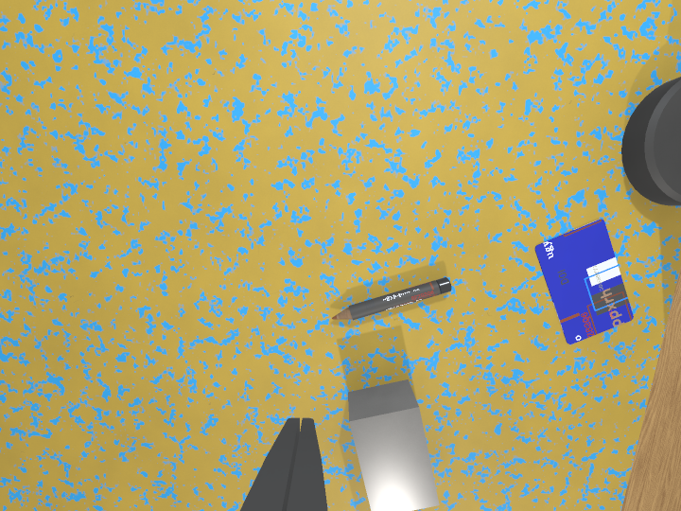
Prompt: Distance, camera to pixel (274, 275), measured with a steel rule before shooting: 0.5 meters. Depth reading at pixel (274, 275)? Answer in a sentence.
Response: The answer is 0.5 meters.

